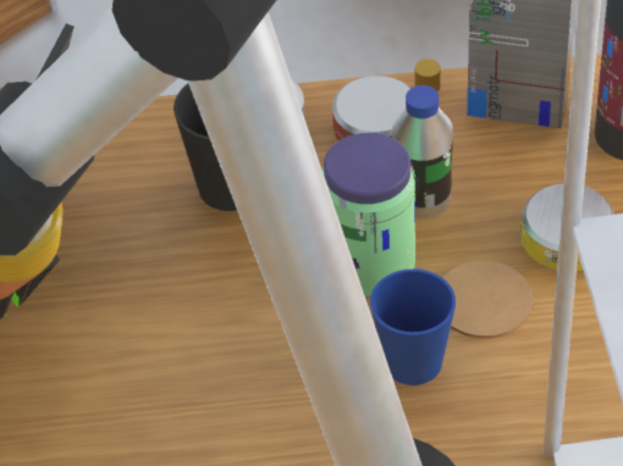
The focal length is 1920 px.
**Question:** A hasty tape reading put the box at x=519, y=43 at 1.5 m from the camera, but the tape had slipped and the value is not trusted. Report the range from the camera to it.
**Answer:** approx. 1.804 m

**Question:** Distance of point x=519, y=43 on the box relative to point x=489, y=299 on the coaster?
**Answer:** approx. 0.252 m

